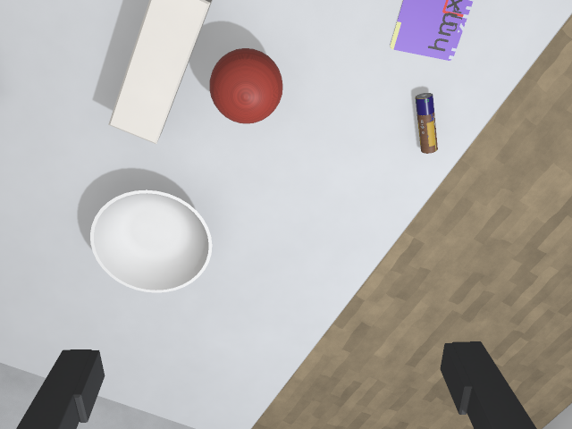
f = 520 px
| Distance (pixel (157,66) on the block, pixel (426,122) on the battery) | 22.3 centimetres |
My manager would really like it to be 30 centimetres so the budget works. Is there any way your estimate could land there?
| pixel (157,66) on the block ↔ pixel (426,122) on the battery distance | 22.3 centimetres |
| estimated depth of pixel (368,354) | 152.6 centimetres |
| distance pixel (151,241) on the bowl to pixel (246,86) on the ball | 19.4 centimetres |
